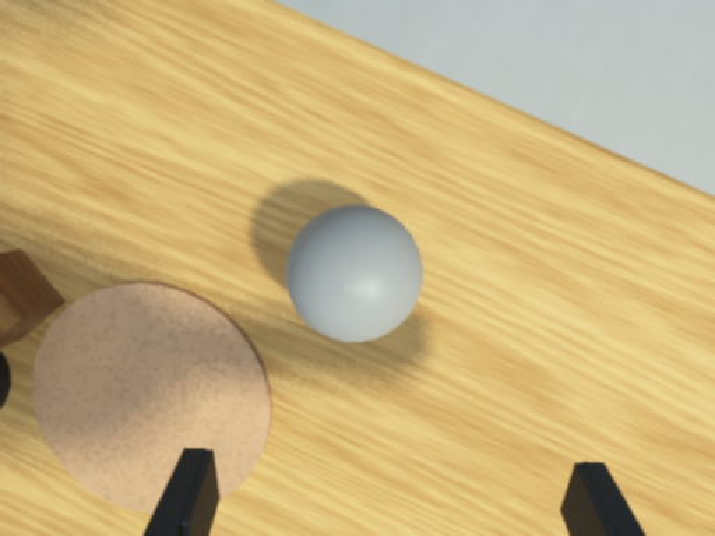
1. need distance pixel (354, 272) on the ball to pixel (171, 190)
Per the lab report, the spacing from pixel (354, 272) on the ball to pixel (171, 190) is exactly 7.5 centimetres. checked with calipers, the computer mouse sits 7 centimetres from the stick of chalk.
7.5 centimetres
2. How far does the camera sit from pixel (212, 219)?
Approximately 16.4 centimetres
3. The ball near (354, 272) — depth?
Approximately 12.5 centimetres
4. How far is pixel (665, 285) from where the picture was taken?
Approximately 15.6 centimetres
